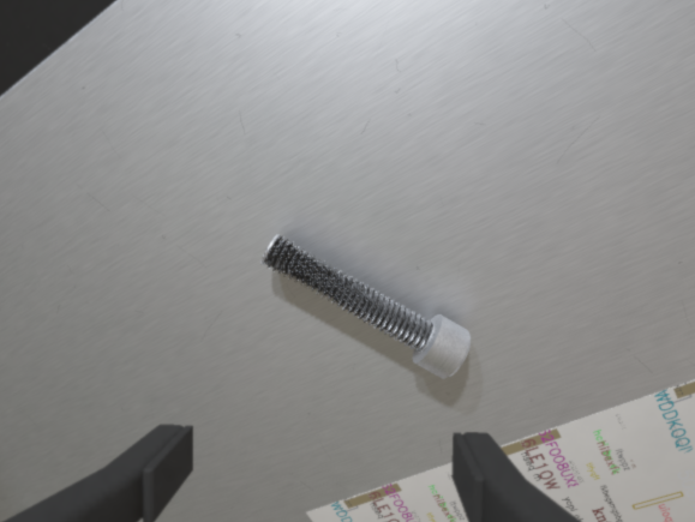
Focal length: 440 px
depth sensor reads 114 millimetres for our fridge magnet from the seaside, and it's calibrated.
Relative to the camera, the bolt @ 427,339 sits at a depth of 240 millimetres.
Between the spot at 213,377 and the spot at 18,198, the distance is 163 millimetres.
